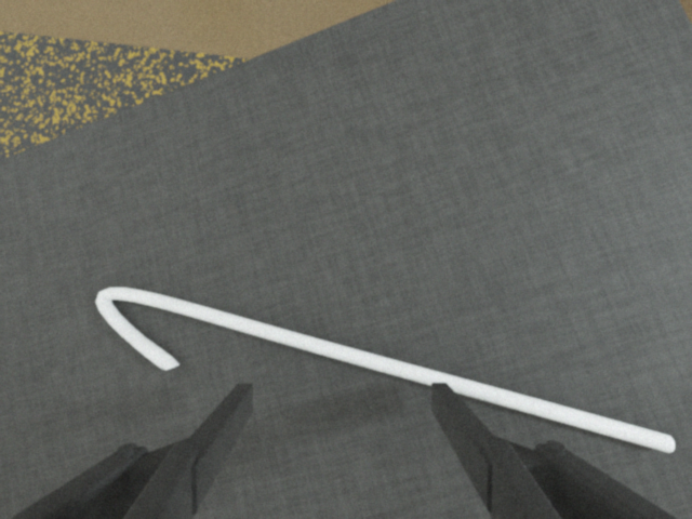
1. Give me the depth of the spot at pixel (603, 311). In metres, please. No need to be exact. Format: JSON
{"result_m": 0.15}
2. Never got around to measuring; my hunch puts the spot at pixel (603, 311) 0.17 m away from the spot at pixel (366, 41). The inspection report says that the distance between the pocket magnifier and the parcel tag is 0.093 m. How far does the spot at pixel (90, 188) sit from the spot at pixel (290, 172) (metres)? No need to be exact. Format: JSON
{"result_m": 0.12}
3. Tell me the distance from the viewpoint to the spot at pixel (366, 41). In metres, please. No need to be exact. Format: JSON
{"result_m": 0.18}
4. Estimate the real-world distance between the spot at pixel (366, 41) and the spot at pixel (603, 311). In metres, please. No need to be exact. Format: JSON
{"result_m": 0.18}
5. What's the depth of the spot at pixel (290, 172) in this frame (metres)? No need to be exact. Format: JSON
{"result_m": 0.17}
